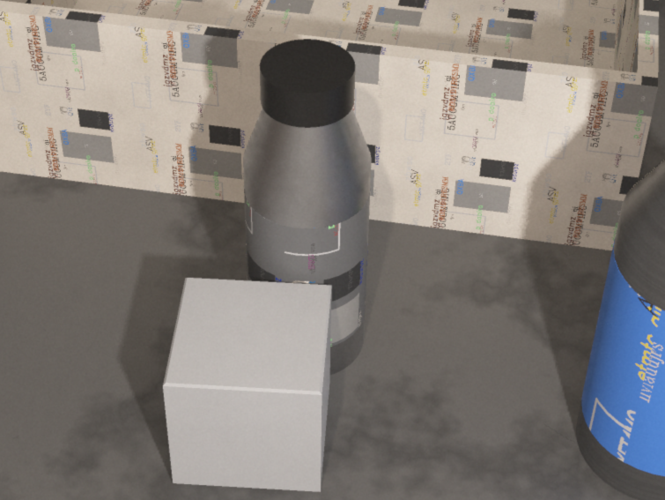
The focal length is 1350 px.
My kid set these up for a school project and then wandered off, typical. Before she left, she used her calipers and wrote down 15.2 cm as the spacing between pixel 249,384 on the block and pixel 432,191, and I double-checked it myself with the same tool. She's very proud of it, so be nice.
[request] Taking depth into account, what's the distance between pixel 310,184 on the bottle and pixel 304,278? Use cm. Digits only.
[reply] 3.9
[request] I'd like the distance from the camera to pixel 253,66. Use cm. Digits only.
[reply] 51.6
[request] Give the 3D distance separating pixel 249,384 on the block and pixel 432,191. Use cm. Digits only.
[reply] 15.2
